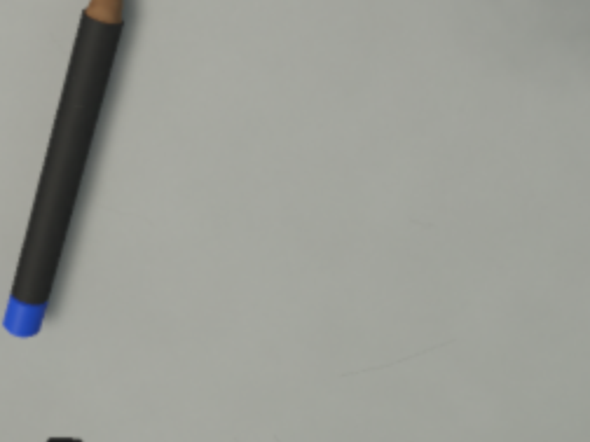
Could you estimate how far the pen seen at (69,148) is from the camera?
Estimated at 0.267 metres.
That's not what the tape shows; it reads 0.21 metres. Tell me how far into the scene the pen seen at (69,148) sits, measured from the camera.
It's 0.21 metres away.
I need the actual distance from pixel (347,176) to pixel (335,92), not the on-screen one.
It comes to 0.02 metres.
